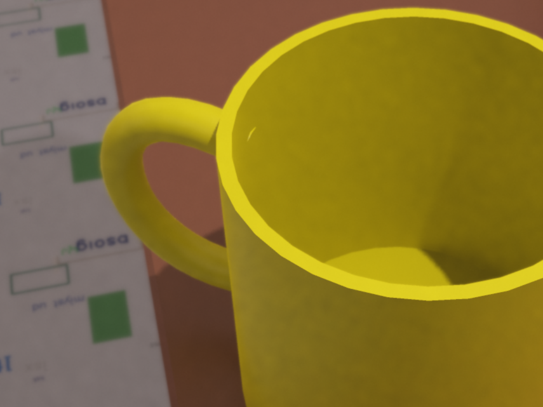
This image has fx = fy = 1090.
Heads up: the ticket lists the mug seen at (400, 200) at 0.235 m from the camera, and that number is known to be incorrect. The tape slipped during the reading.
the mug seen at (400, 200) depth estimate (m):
0.28
